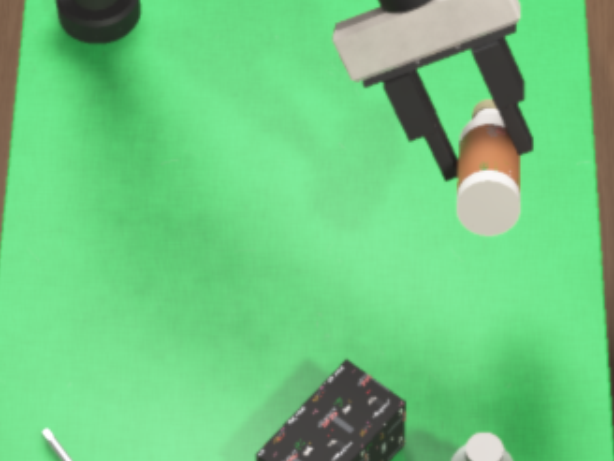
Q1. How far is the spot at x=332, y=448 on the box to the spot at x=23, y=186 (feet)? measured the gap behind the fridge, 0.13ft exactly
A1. roughly 1.4ft

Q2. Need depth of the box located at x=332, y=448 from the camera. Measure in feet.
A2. roughly 6ft

